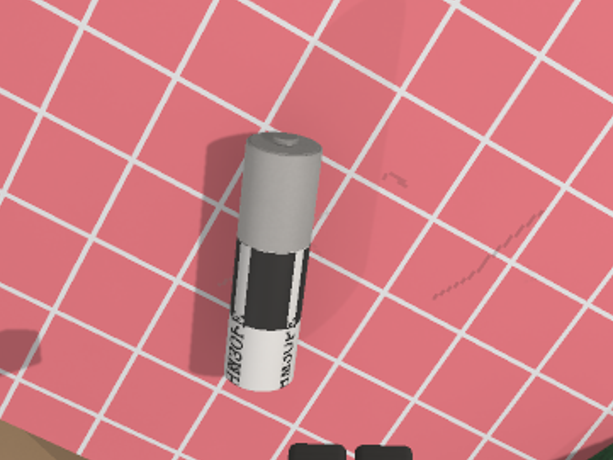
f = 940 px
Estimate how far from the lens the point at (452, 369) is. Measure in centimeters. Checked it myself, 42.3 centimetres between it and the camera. 42.3 centimetres
